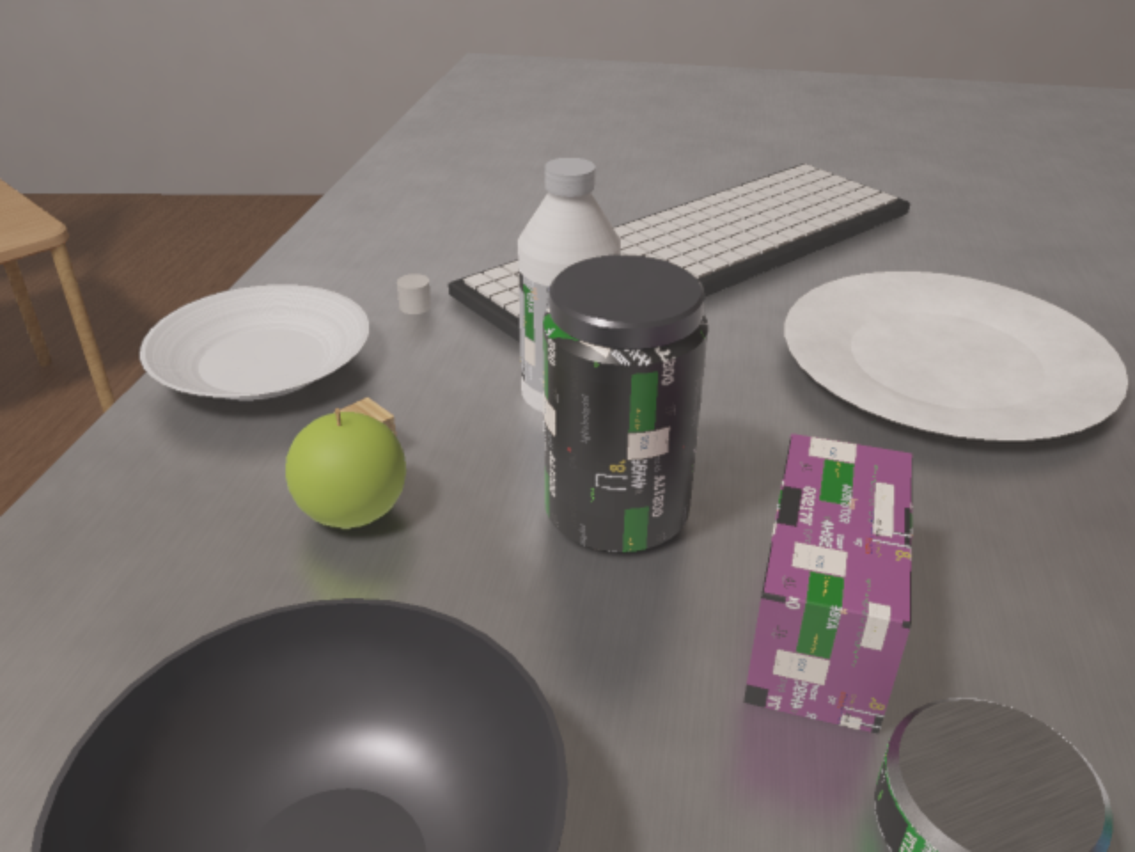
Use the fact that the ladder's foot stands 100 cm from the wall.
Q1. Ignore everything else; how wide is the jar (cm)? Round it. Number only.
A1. 8

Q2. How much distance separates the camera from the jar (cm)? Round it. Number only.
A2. 48

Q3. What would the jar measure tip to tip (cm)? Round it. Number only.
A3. 16

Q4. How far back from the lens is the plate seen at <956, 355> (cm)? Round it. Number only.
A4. 71

